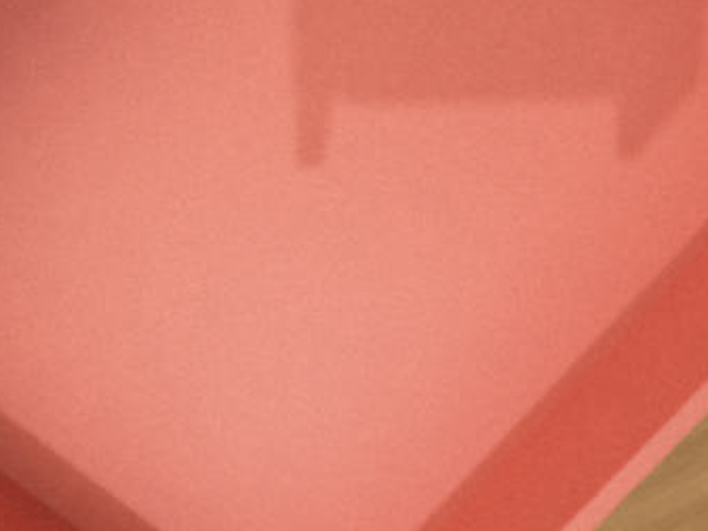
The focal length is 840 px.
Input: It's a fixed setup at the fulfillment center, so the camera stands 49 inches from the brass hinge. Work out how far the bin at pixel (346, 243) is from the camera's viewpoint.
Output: 10.5 inches
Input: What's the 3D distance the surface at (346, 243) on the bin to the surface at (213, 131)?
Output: 2.1 inches
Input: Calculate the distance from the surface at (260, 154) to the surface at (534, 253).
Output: 3.6 inches
